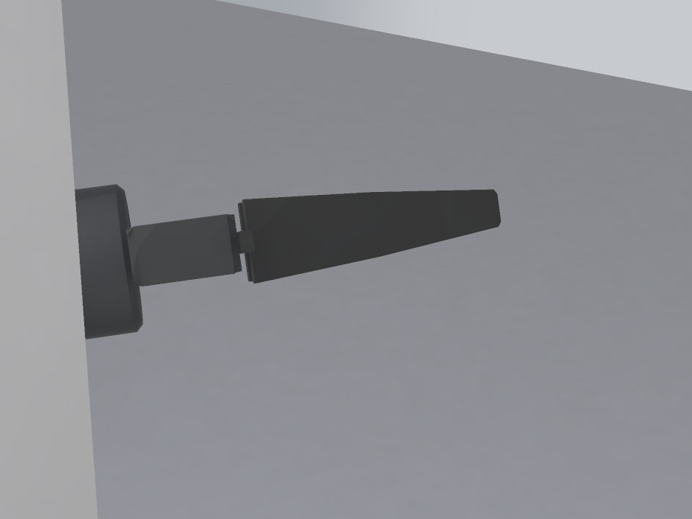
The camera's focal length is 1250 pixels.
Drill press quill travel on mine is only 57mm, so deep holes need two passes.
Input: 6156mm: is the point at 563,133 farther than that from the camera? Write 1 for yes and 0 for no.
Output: 0
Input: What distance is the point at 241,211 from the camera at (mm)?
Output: about 585mm
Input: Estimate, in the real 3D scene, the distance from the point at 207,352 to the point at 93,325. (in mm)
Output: about 2215mm
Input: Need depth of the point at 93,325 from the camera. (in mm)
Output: about 545mm
